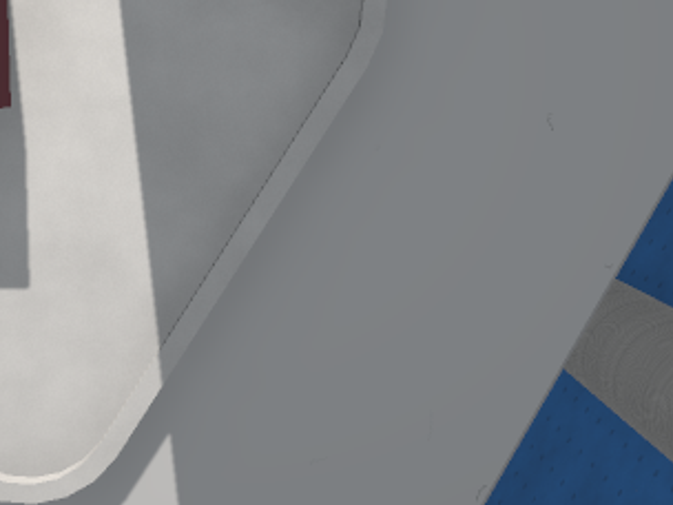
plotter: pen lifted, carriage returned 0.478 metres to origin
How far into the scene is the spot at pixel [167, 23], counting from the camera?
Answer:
roughly 0.371 metres
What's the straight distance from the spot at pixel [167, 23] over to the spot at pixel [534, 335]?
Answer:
roughly 0.175 metres
